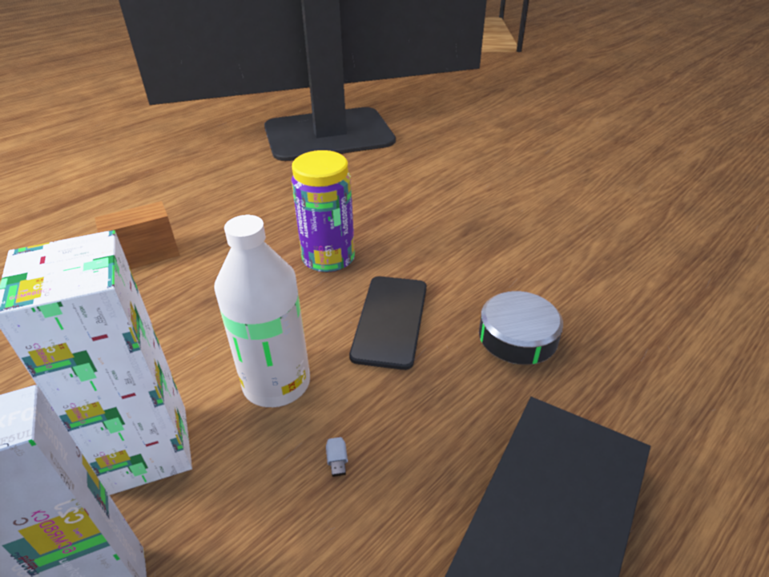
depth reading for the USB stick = 47.5 cm.
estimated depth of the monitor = 89.5 cm.
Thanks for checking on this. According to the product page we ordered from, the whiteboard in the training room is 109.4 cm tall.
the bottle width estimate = 6.5 cm.
